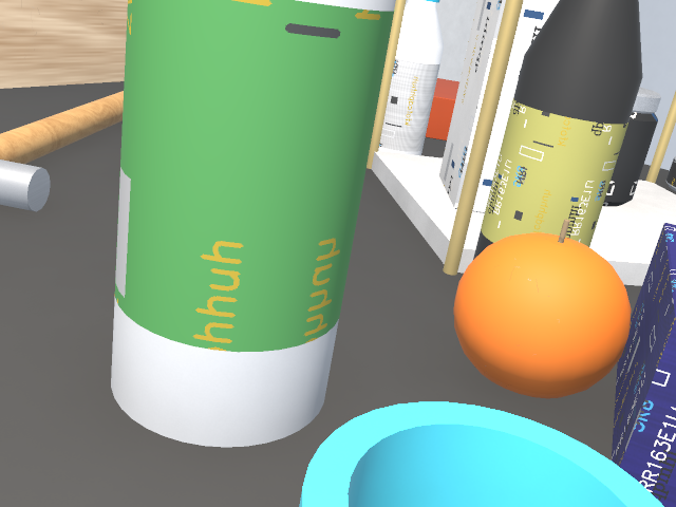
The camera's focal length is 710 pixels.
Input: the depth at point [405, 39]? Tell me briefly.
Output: Estimated at 63.3 centimetres.
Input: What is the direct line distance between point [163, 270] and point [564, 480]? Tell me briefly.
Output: Straight line: 14 centimetres.
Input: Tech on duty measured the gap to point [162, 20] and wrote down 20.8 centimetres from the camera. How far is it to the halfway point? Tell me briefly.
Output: Going by the figure you gave, it's 10.4 centimetres.
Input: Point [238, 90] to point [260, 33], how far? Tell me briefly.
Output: Straight line: 1.7 centimetres.
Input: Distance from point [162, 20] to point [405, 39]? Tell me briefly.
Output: 45.2 centimetres
